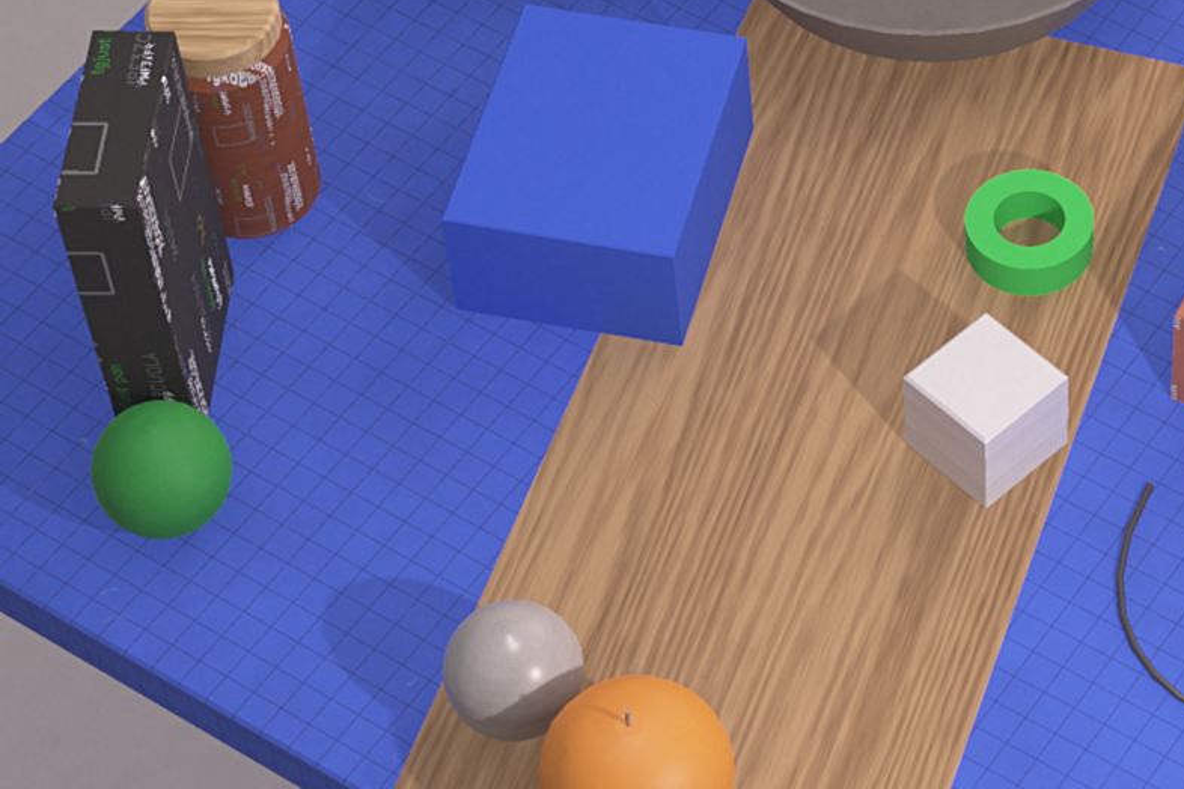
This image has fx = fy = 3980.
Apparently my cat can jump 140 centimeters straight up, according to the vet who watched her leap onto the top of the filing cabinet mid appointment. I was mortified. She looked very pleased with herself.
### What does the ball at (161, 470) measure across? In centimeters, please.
6 centimeters.

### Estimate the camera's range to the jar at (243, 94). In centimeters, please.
170 centimeters.

